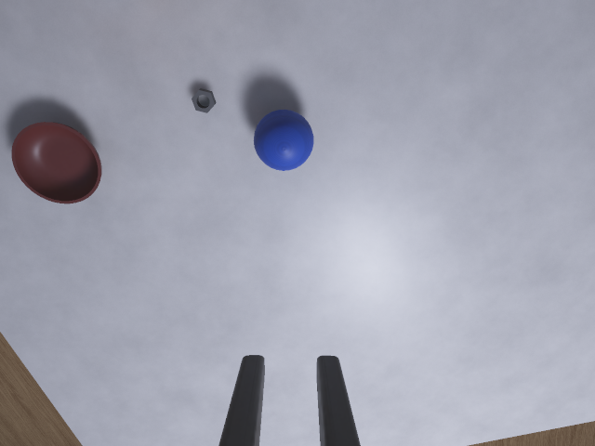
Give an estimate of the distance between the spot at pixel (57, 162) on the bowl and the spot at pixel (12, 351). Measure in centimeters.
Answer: Around 149 centimetres
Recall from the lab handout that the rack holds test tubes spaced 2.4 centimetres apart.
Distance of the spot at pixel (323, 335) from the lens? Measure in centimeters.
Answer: Around 54.3 centimetres
